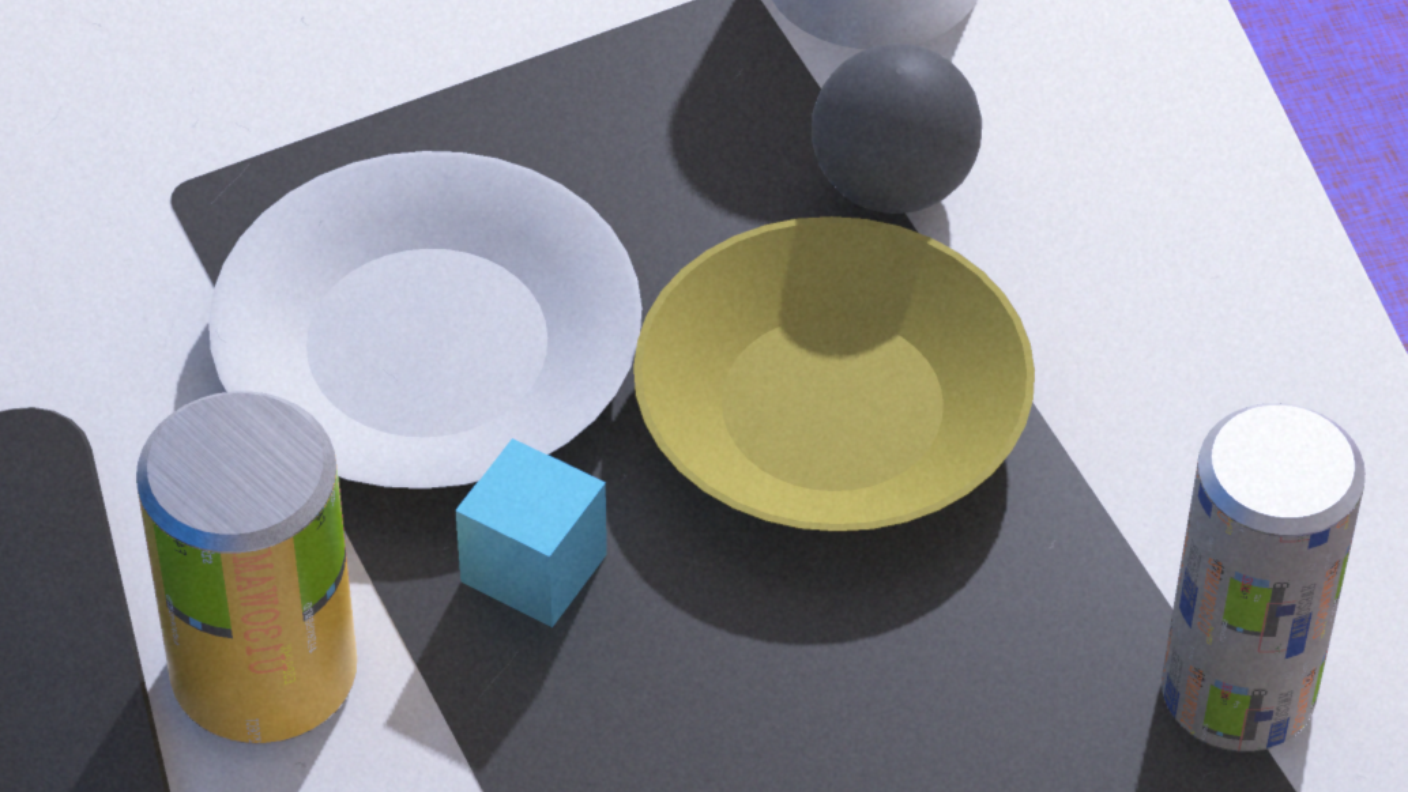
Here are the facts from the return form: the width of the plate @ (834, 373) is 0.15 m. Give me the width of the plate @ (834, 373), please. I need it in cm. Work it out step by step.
Real span = 15.0 cm (from the question)
Answer: 15.0 cm
